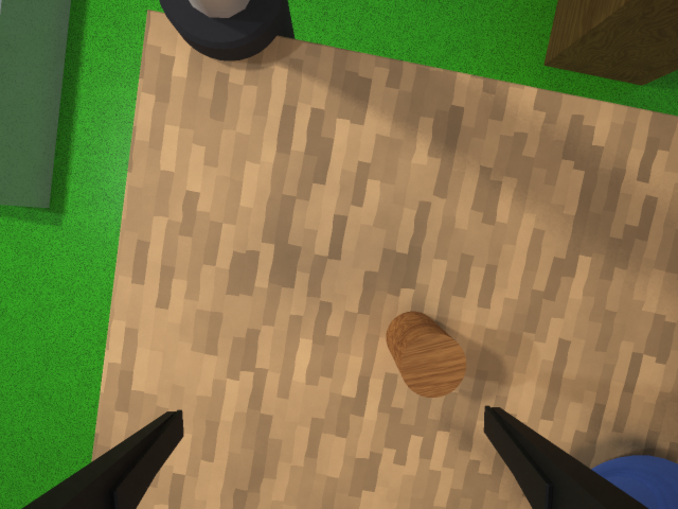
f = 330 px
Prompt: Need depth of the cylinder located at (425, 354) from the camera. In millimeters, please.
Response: 216mm

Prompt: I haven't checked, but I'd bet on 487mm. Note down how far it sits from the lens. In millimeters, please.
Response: 216mm

